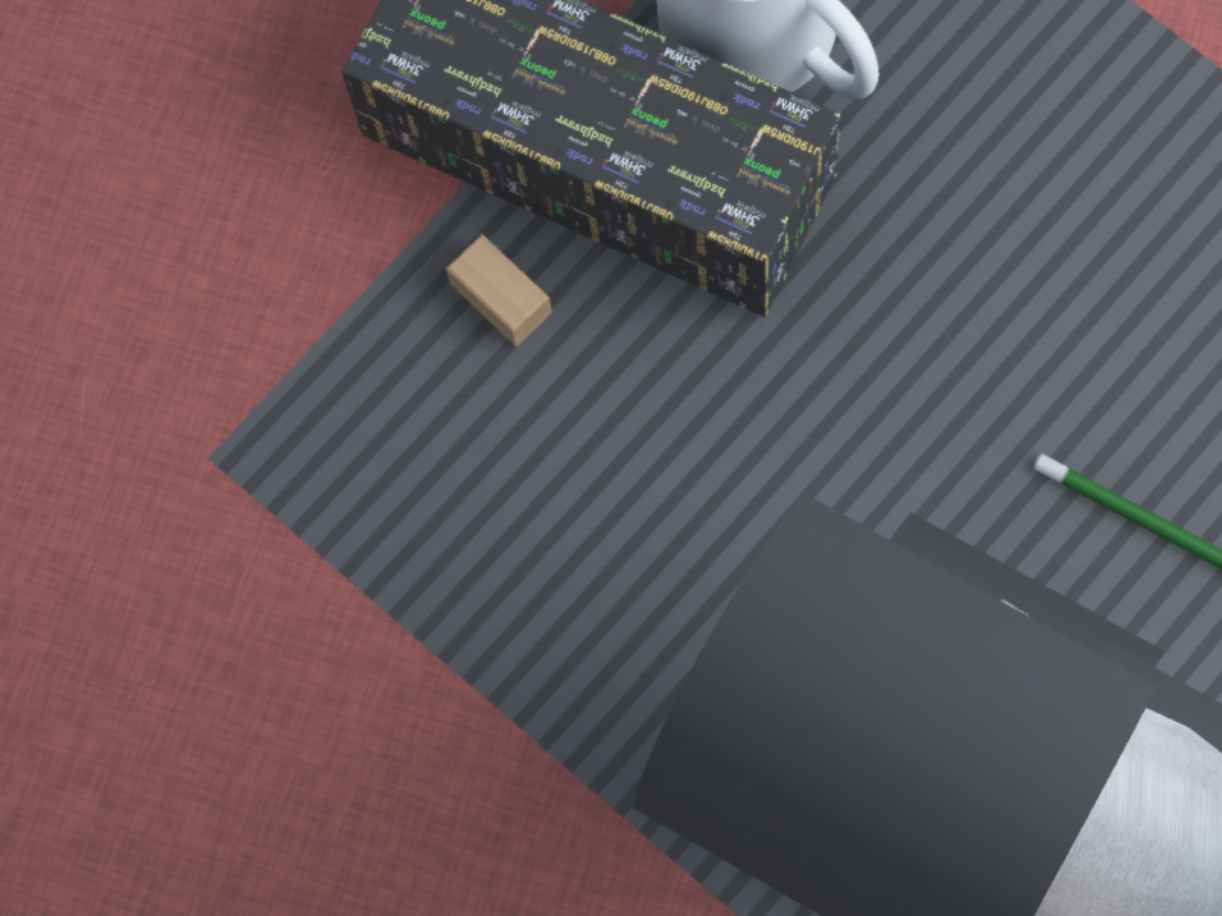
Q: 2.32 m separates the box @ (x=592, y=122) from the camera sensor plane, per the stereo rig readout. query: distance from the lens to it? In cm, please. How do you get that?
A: Depth ≈ 232.0 cm, as given
No estimate is needed, so the answer is 232.0 cm.
